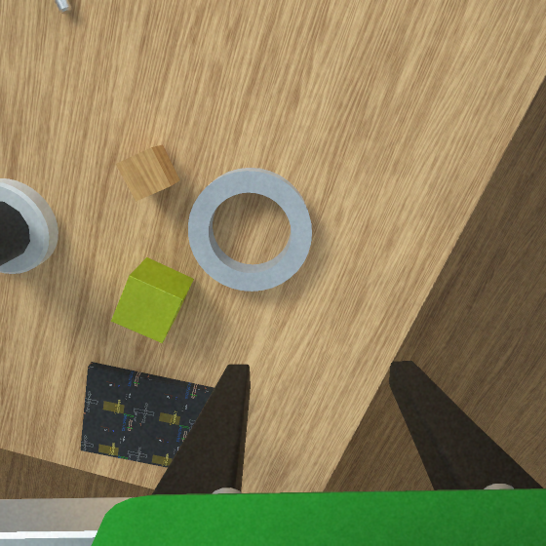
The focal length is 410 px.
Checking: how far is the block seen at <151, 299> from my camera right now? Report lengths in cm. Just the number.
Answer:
36.8
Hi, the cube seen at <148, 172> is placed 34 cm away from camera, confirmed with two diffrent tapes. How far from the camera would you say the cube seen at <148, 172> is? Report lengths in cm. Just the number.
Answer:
34
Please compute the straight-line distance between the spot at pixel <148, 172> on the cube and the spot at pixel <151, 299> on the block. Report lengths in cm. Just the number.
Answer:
11.1
